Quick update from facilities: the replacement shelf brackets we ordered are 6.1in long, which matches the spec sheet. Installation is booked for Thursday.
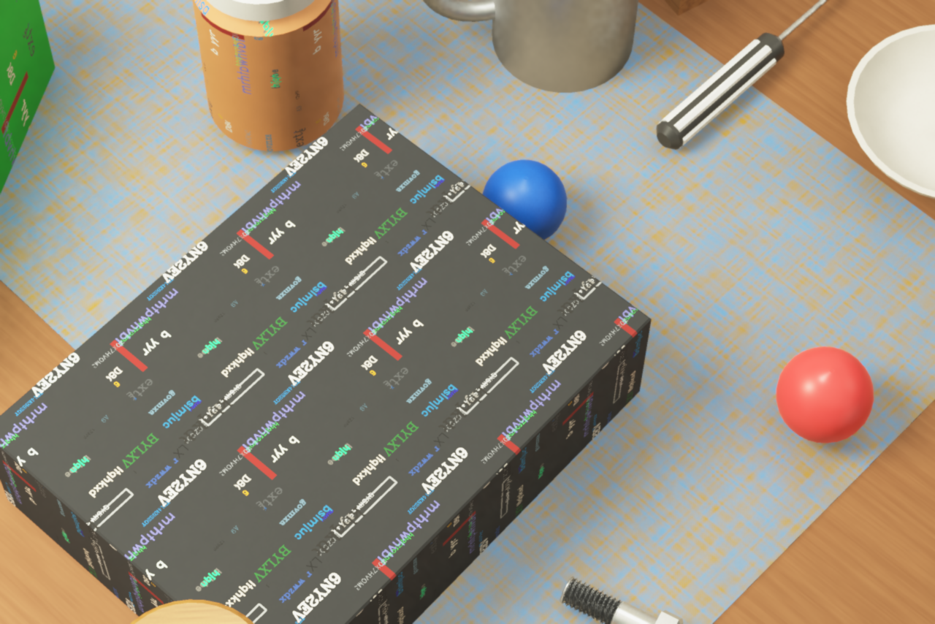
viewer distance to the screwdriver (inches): 38.5
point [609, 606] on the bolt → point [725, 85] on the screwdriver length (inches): 10.3
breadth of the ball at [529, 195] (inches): 1.4
